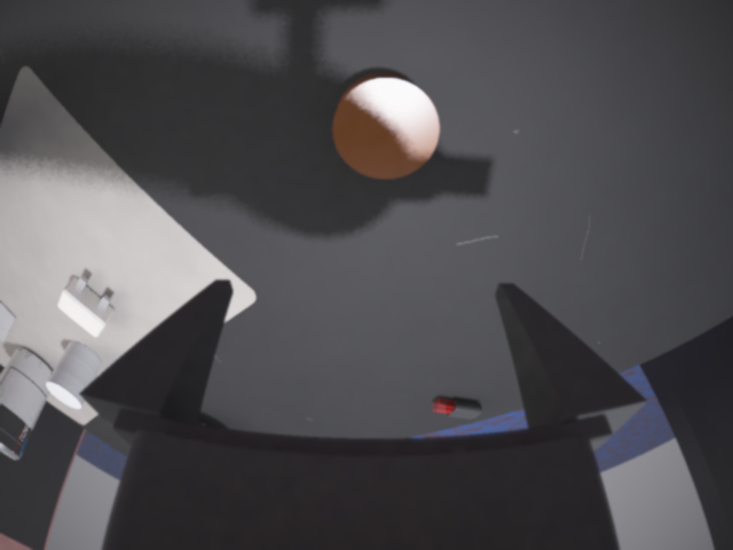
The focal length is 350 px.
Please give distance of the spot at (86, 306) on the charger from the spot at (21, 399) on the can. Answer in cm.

It comes to 20.7 centimetres.

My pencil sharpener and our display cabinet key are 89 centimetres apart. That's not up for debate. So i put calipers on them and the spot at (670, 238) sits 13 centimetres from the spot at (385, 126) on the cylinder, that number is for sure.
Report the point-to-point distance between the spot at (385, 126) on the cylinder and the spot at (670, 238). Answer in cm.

Straight line: 13 centimetres.

